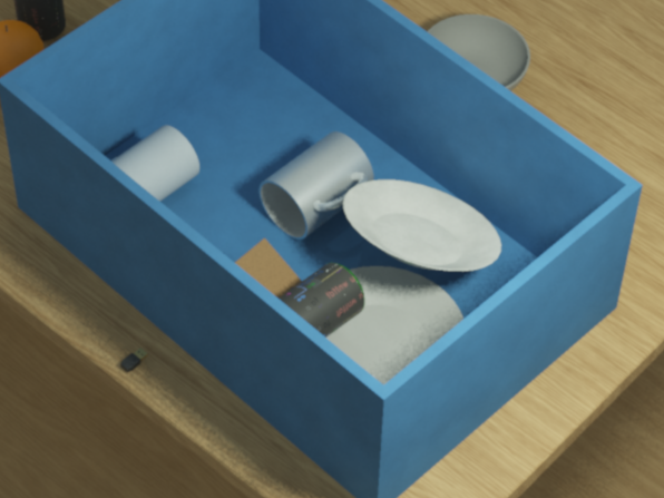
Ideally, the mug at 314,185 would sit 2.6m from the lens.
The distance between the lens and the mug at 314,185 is 2.3m.
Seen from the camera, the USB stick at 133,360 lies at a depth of 2.3m.
